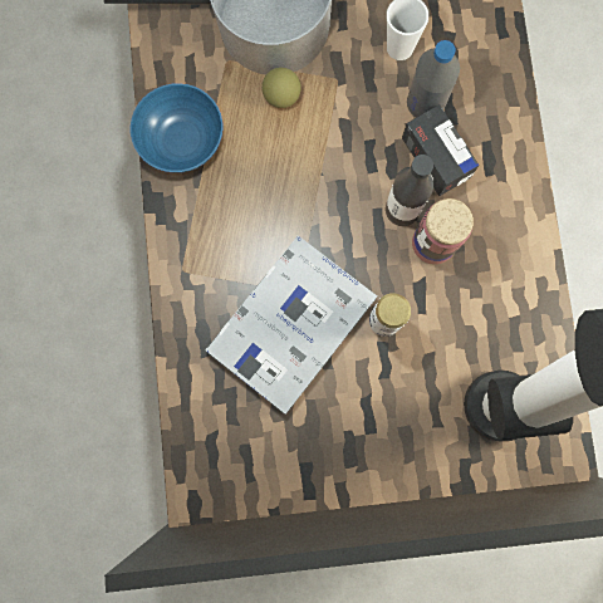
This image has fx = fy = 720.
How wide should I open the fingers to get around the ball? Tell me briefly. It measures about 2.6 inches.
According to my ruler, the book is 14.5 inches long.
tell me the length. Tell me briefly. The stated value is 14.5 inches.
